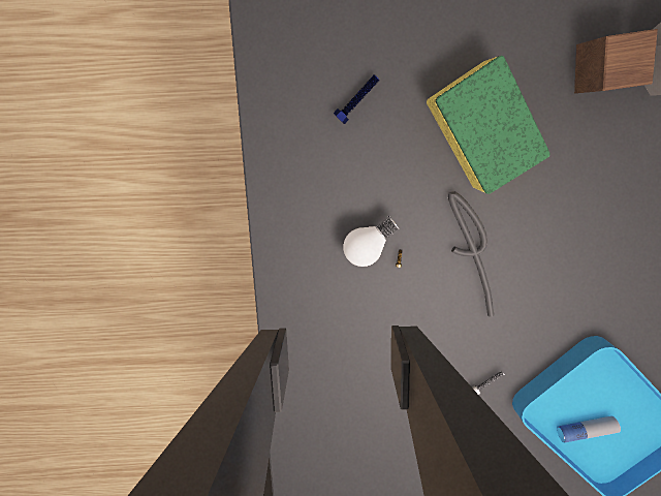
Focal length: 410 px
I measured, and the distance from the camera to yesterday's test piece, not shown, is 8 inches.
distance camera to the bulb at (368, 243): 15 inches
